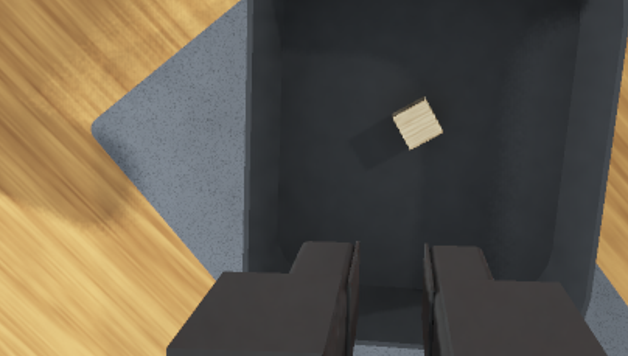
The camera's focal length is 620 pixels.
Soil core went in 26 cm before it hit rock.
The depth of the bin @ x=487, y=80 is 40 cm.
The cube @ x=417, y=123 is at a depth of 39 cm.
